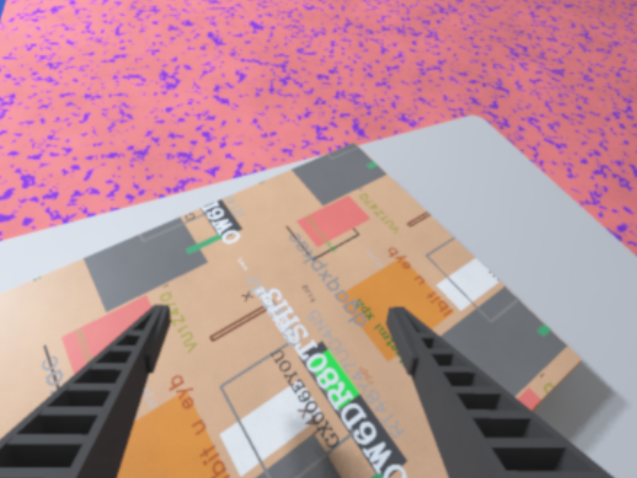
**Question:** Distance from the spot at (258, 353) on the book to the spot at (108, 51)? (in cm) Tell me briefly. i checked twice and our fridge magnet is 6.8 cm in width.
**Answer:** I'd say 28.4 cm.

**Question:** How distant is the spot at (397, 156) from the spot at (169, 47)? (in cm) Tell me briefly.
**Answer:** Around 21.5 cm.

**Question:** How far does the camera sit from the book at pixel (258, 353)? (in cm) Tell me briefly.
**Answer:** 16.1 cm, roughly.

